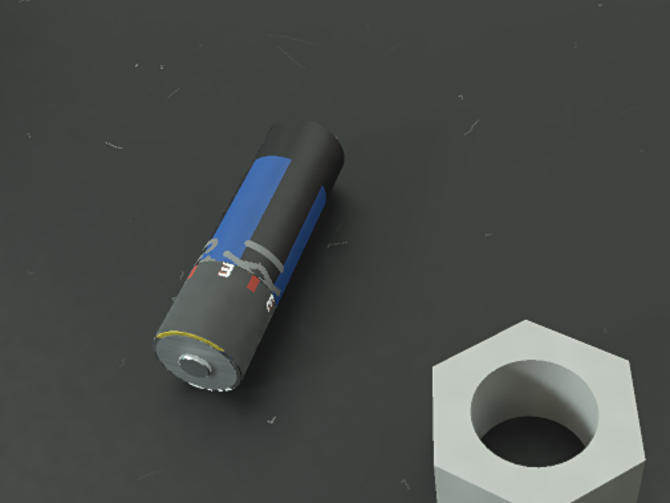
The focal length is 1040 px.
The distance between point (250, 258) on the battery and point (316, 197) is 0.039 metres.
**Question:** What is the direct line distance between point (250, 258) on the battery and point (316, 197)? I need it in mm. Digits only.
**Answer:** 39

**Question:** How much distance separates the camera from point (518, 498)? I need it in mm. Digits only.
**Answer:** 256

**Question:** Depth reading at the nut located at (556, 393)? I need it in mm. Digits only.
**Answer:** 291

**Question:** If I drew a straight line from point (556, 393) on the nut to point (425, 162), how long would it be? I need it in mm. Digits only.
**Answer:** 119

